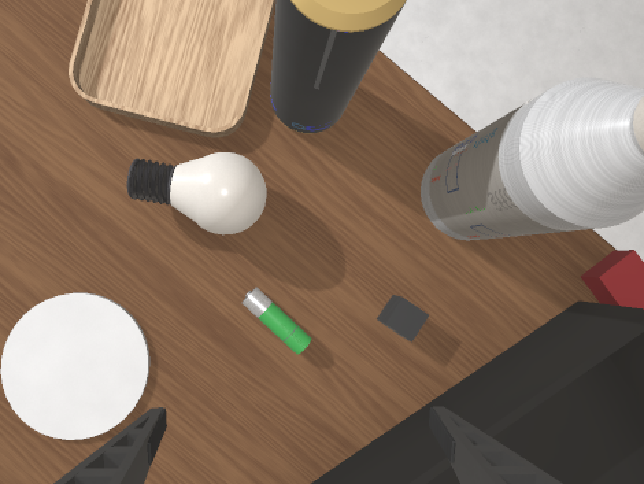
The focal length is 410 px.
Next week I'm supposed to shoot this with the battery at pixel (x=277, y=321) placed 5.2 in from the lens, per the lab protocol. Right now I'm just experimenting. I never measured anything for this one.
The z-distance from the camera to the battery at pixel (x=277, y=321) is 10.3 in.
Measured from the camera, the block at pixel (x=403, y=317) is 10.5 in away.
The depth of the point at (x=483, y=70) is 42.5 in.
